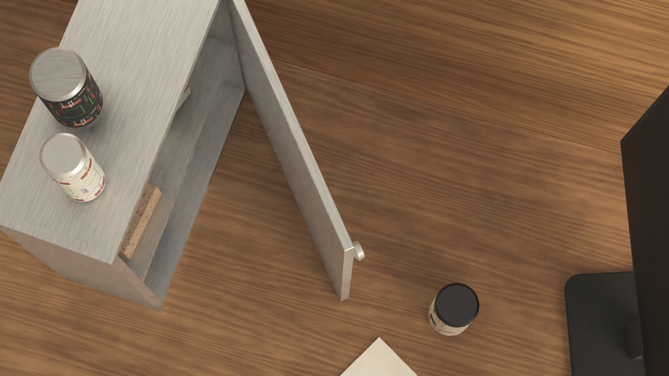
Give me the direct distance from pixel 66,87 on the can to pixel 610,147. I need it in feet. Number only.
4.2
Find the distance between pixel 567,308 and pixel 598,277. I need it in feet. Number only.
0.2
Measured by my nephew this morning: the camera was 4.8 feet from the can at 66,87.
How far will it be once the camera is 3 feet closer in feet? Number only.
1.8
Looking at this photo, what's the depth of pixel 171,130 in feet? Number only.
5.9
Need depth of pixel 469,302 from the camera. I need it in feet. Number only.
6.1
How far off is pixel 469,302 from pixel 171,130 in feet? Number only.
1.7
